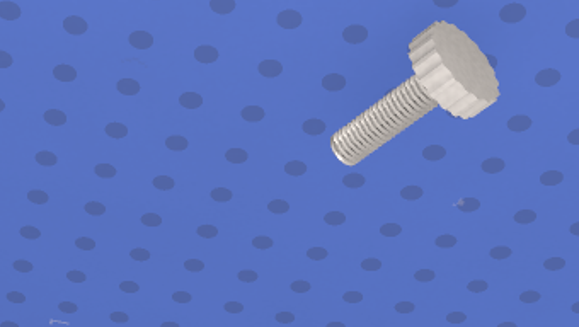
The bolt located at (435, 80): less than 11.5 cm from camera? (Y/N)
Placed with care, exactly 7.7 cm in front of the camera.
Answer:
Y.
